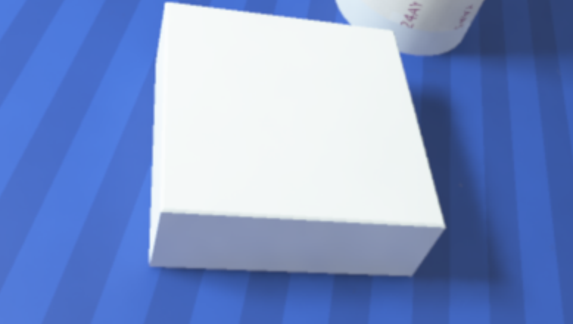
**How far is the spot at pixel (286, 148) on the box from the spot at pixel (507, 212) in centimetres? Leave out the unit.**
10

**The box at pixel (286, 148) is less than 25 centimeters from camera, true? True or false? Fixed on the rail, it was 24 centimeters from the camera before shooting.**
true

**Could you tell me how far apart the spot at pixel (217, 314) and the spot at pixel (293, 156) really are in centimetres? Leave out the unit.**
5

